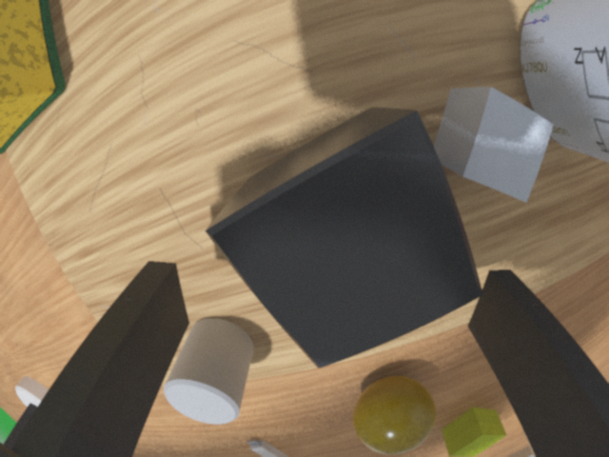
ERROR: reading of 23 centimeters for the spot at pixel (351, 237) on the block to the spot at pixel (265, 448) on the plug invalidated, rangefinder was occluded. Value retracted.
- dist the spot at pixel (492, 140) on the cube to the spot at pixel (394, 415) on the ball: 11.6 centimeters.
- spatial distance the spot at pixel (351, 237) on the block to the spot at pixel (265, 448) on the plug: 20.2 centimeters.
